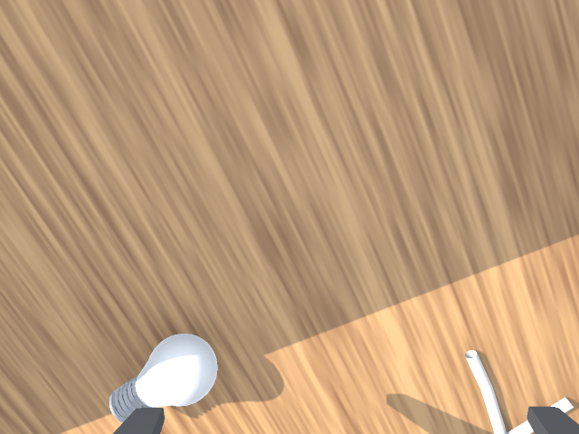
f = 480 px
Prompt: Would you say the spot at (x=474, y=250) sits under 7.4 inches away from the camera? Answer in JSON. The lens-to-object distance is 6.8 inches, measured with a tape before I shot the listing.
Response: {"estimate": true}

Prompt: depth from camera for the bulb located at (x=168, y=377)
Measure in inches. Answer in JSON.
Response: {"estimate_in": 6.5}

